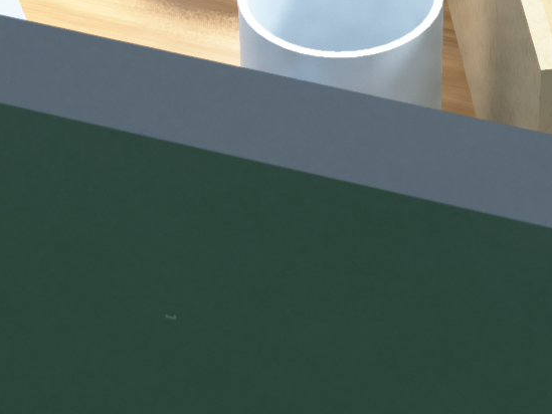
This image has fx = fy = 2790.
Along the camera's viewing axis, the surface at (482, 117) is 1097 millimetres out.
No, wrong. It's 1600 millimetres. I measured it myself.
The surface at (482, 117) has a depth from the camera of 1600 millimetres.
